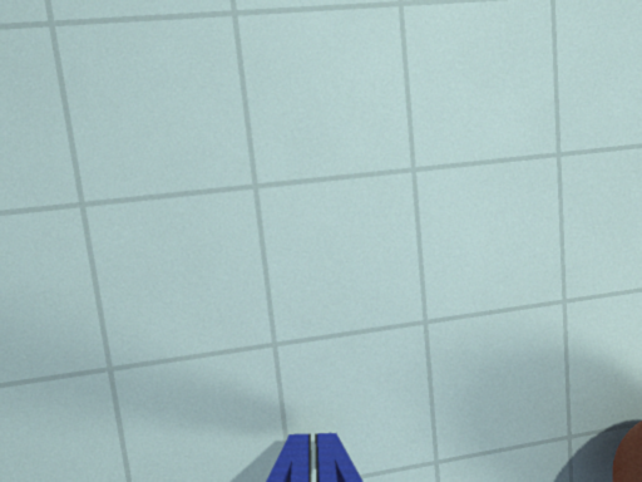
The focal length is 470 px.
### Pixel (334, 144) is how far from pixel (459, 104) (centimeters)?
3.2 centimetres

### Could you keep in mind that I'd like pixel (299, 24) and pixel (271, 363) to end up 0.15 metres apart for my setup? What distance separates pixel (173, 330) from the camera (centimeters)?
10.8 centimetres

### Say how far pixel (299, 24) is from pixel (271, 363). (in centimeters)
7.9 centimetres

